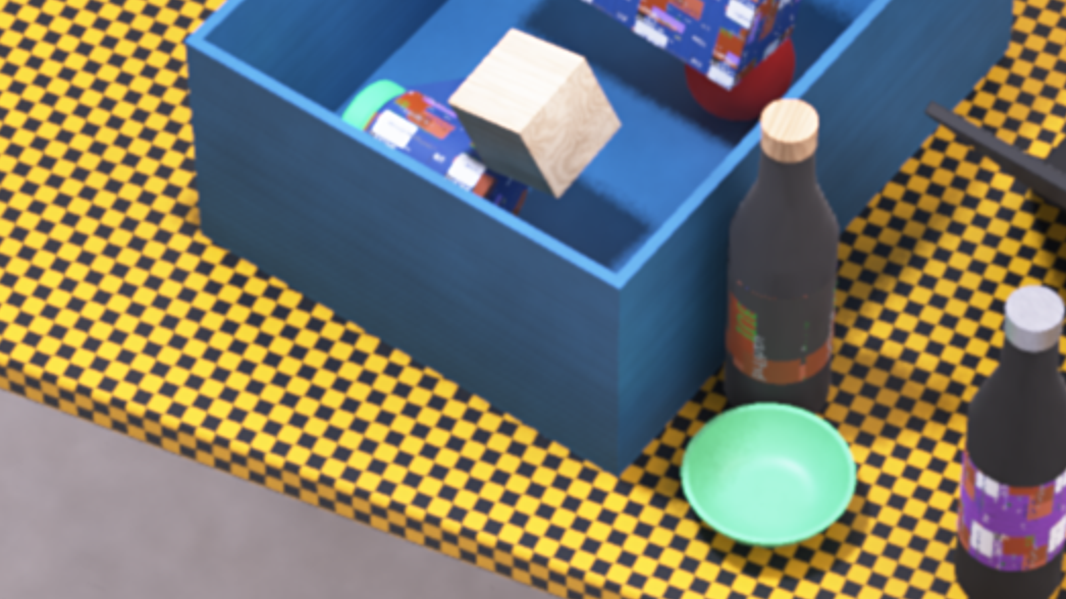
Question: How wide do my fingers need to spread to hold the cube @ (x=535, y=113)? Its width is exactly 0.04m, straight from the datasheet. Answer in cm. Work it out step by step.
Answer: Actual size = 4.0 cm, as given
There's nothing to calculate: the width is 4.0 cm.
